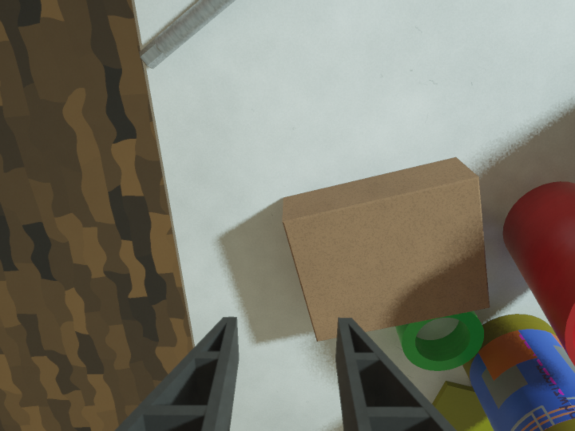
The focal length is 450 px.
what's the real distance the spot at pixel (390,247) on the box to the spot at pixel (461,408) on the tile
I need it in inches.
About 6.2 inches.

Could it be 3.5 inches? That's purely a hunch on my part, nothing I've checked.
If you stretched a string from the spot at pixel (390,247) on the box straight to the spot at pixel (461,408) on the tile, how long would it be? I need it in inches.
About 6.2 inches.

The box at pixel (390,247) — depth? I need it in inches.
About 8.8 inches.

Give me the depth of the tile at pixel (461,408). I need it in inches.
About 12 inches.

